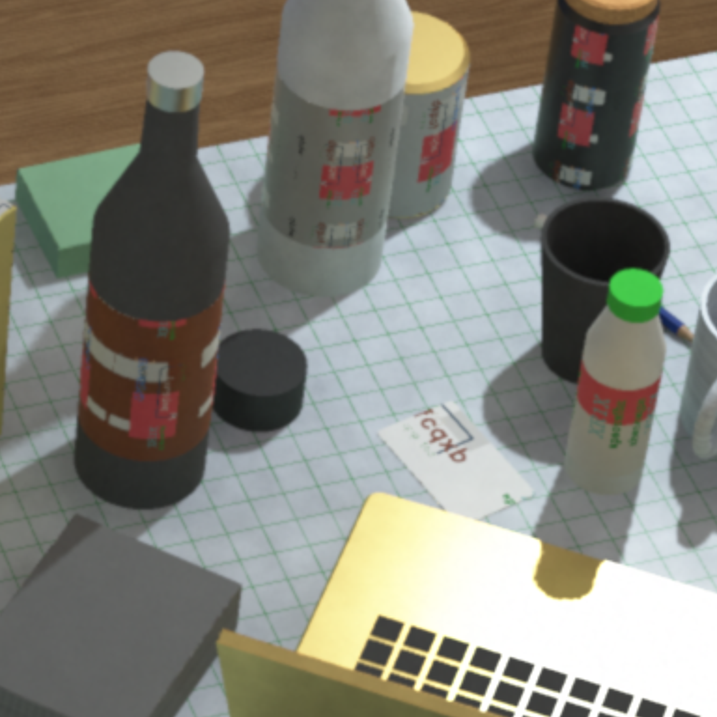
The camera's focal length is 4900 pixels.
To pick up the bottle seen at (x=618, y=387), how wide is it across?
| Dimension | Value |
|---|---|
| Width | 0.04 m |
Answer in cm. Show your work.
True size ≈ 4.0 cm, as given
No estimate is needed, so the answer is 4.0 cm.
